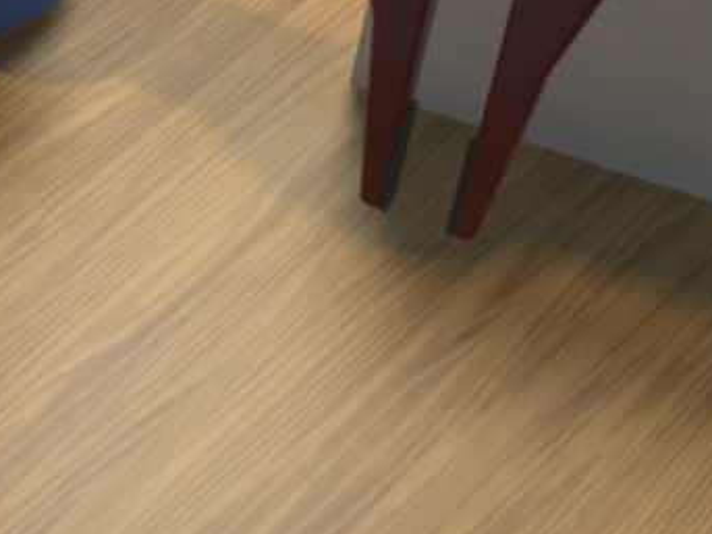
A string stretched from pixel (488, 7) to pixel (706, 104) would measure 8.1 cm.
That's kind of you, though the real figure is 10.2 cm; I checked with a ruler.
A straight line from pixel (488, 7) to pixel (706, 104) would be 10.2 cm long.
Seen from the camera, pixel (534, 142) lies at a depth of 140.8 cm.
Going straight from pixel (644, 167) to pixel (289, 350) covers 19.3 cm.
